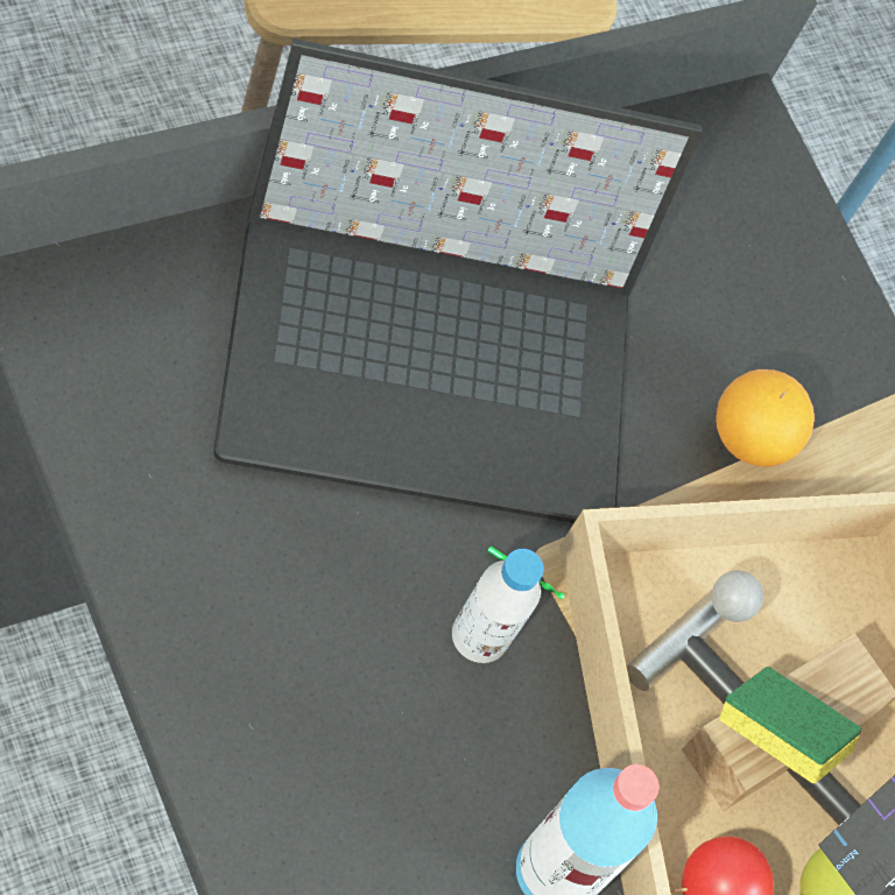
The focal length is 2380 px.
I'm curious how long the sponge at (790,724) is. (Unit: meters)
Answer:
0.1 metres
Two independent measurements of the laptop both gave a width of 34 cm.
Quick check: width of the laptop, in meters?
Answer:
0.34 metres
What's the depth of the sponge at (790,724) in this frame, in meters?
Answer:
1.88 metres
